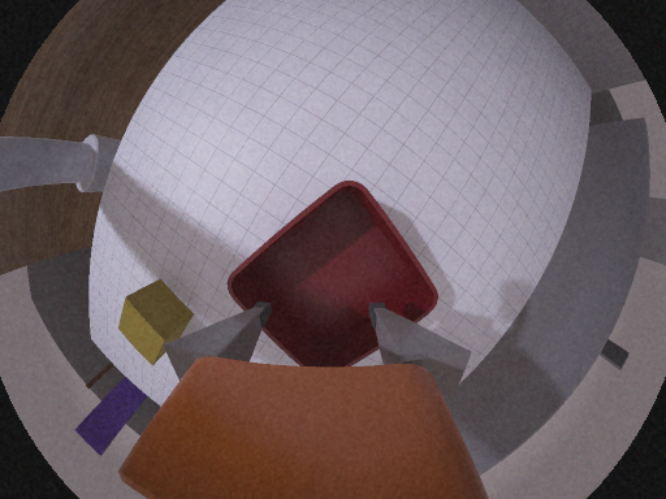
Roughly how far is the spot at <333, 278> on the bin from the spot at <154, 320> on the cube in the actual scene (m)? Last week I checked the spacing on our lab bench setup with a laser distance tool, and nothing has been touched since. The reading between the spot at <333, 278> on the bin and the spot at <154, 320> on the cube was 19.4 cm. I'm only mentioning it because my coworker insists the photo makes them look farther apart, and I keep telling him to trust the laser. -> 0.194m
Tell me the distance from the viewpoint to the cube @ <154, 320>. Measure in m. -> The camera is 0.167m from the cube @ <154, 320>.
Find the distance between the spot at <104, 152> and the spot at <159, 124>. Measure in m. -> It comes to 0.122m.
